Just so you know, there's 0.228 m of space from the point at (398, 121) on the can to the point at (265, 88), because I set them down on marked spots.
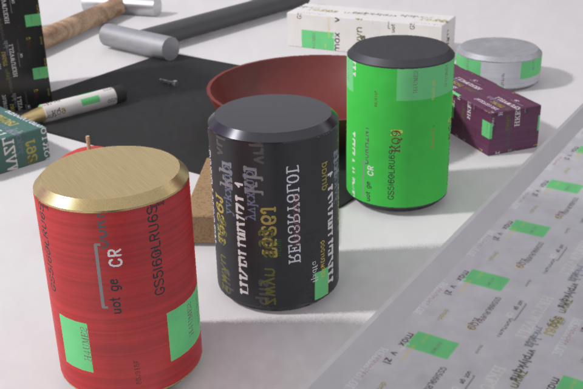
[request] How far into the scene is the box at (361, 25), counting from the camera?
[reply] About 0.917 m
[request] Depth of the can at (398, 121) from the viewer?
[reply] About 0.545 m
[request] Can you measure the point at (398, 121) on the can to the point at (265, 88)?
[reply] 0.228 m
